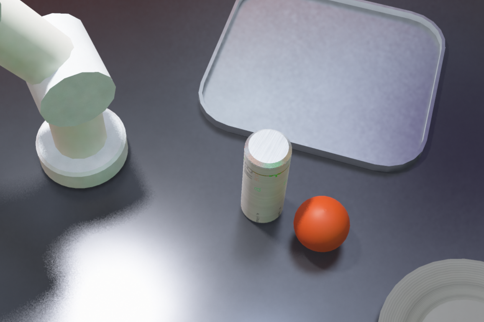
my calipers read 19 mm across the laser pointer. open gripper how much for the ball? 65 mm.
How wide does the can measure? 51 mm.
